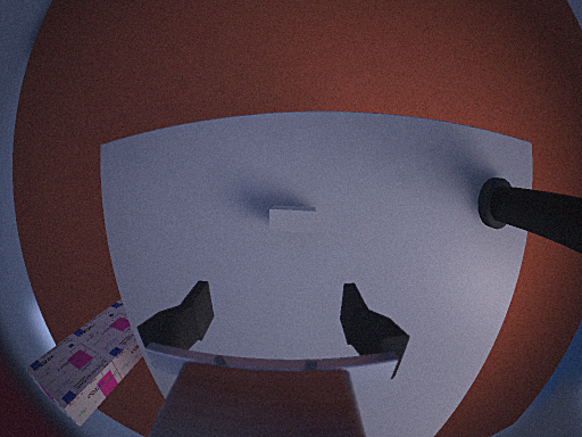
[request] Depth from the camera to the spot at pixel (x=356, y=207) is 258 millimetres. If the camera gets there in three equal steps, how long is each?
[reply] 86 millimetres
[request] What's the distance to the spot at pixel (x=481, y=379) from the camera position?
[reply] Around 1099 millimetres
